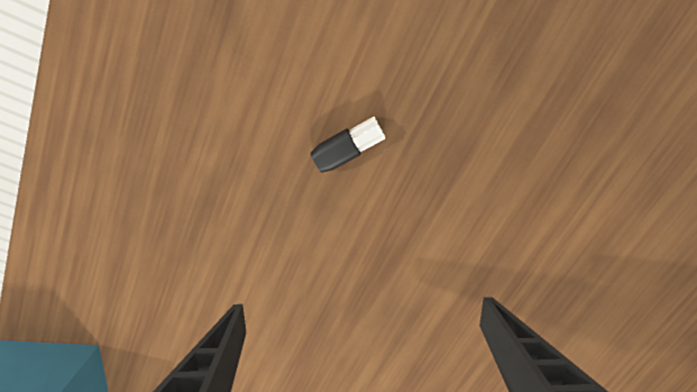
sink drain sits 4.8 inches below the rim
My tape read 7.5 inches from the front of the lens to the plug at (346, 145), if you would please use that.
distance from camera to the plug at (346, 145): 7.5 inches.
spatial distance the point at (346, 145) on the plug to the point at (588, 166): 5.1 inches.
